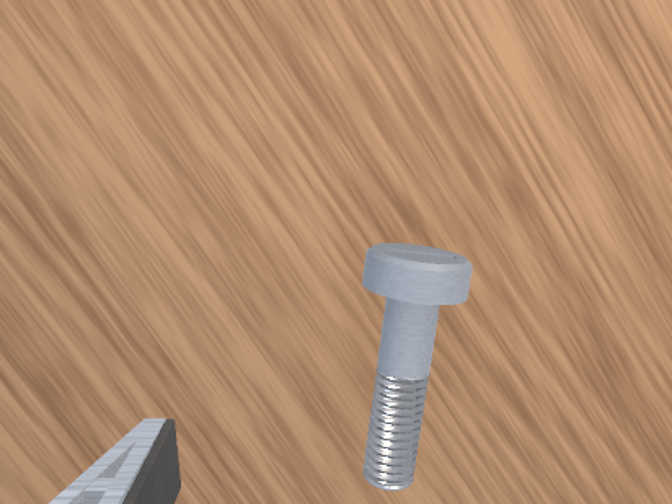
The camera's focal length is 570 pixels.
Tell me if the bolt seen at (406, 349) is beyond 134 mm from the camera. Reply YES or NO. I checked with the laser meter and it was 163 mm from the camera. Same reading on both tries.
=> YES
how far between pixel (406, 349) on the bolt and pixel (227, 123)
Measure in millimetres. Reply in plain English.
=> I get 86 mm.
